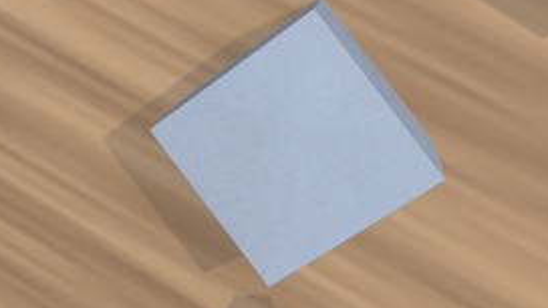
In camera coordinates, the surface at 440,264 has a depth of 18cm.
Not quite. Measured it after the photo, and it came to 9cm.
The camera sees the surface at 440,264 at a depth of 9cm.
